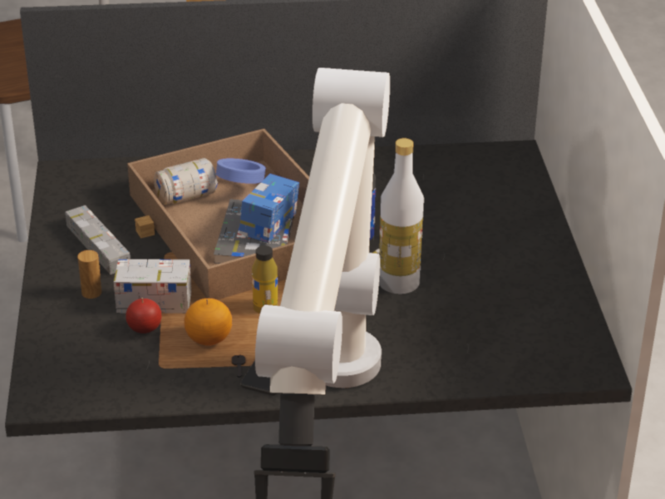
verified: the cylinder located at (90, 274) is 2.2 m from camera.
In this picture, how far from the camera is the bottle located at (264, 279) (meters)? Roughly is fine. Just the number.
2.2
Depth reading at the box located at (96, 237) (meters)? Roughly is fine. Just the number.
2.3
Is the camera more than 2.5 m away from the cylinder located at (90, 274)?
no
